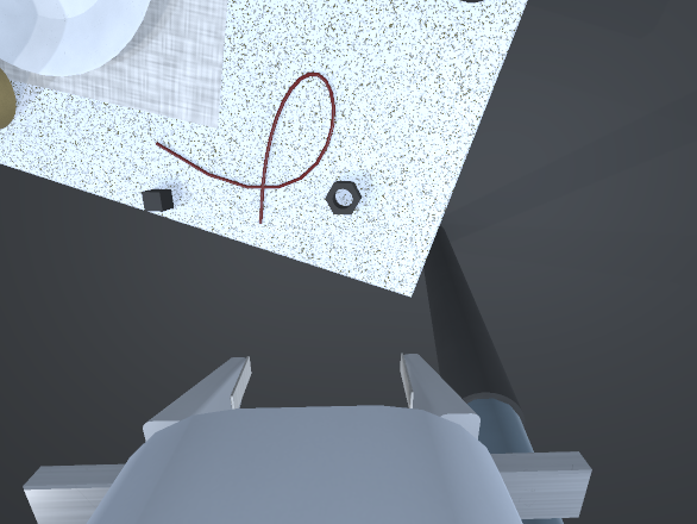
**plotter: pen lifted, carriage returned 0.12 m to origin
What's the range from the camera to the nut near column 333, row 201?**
0.371 m

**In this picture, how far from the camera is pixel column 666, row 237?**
1.102 m

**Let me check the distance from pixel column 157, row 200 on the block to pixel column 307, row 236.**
0.165 m

